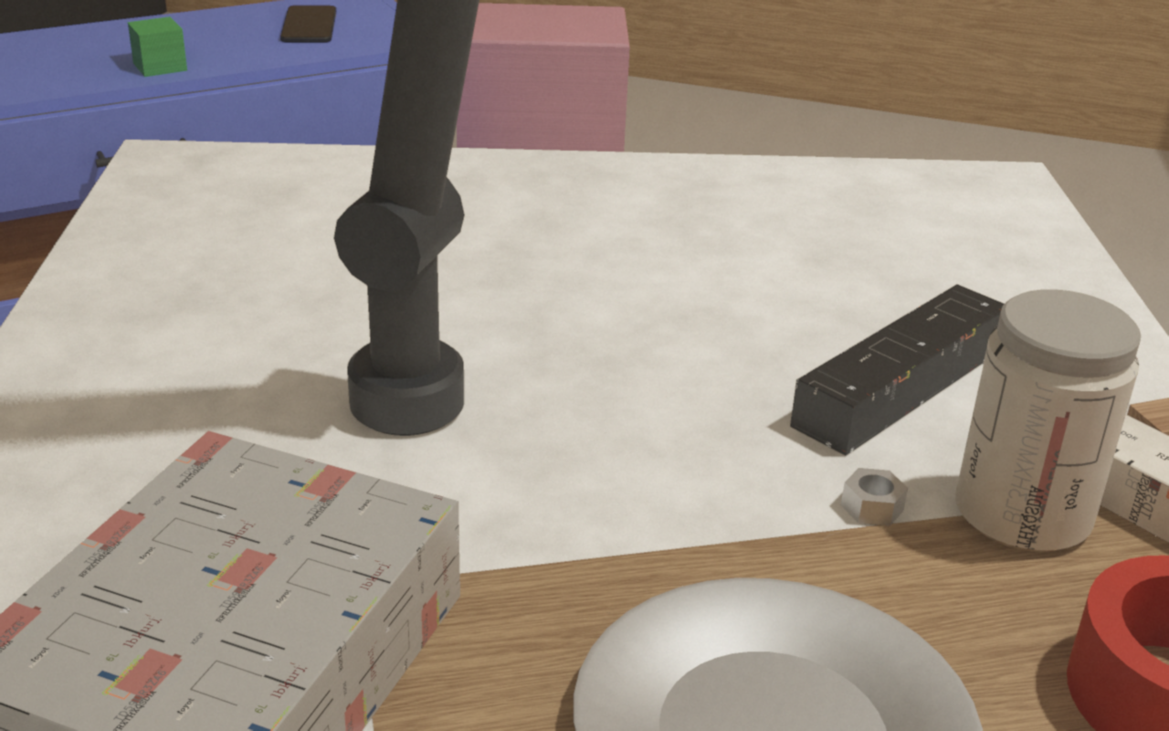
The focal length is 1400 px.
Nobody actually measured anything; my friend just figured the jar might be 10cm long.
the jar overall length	15cm
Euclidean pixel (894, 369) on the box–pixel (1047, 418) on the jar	15cm
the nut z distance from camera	81cm
